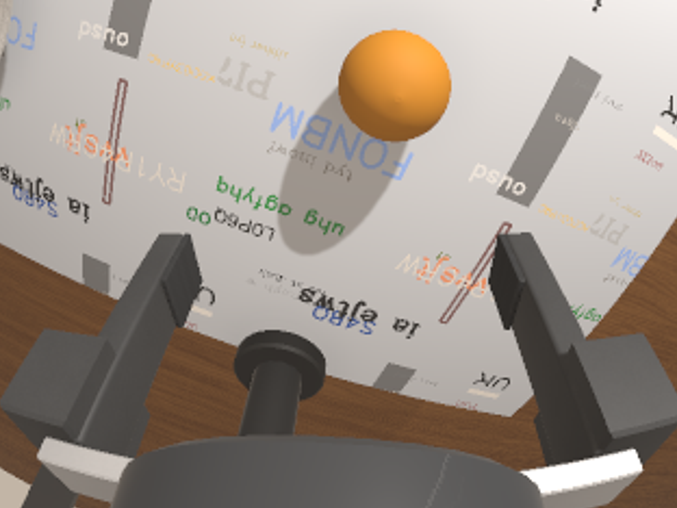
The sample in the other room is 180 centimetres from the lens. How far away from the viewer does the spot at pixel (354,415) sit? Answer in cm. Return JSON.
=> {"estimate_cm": 172.3}
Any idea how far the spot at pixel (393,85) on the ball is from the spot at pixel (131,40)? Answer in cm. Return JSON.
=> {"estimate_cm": 19.5}
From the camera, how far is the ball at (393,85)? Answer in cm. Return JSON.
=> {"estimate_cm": 21}
